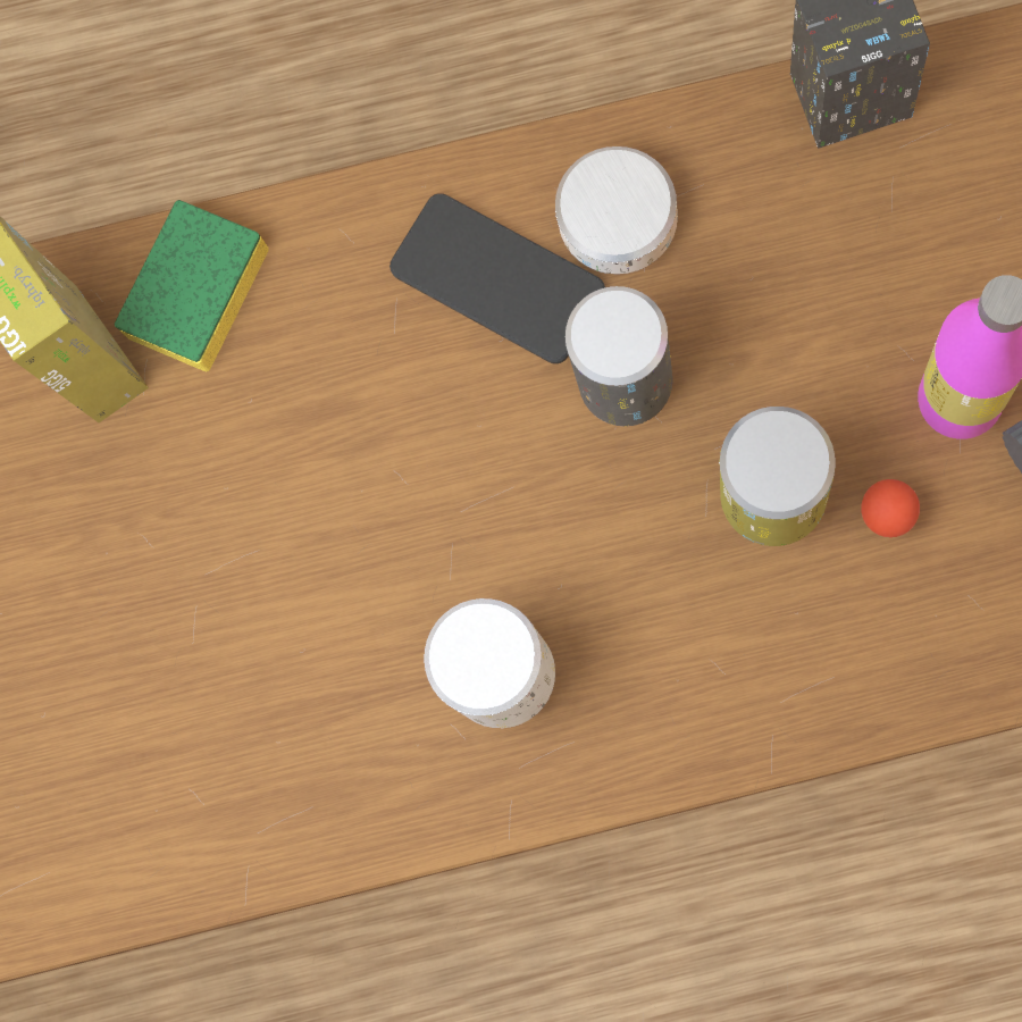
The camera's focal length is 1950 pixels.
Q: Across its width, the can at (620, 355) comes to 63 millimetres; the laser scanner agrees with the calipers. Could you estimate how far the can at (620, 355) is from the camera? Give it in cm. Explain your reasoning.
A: Physical span ≈ 6.3 cm (your figure)
Endpoints: (574, 370), (668, 342)
Span in the image = sqrt((668 - 574)^2 + (370 - 342)^2) = 98 px
Distance from the camera = focal length * physical span / span in the image = 1950 * 6.3 / 98 = 125.4 cm
